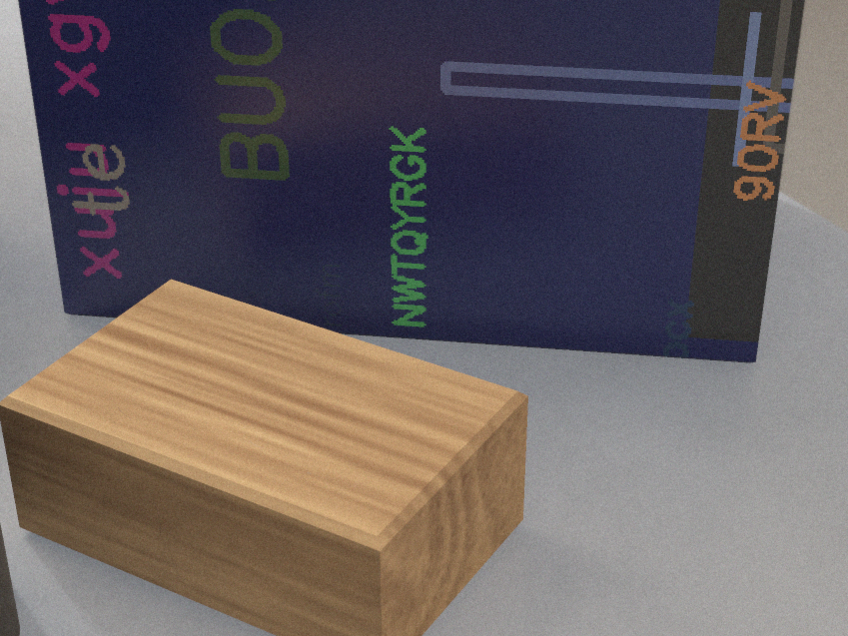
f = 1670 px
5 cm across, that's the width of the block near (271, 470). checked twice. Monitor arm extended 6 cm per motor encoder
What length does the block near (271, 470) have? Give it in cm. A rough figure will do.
8
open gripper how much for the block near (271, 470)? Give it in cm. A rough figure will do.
5
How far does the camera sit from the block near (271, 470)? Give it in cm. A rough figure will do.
24
